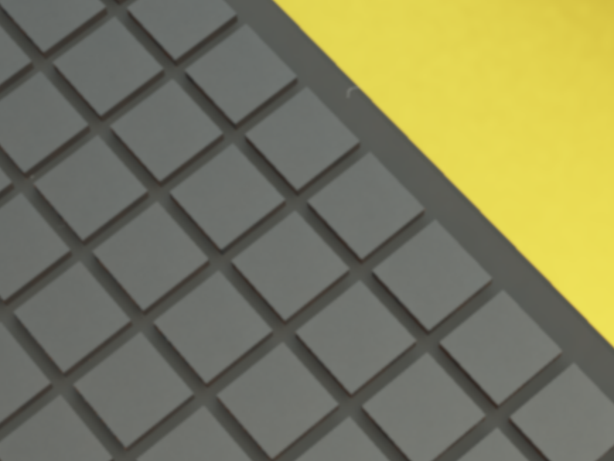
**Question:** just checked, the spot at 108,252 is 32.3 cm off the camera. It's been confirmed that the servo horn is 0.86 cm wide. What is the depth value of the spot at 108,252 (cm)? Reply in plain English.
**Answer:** 32.3 cm from the camera.

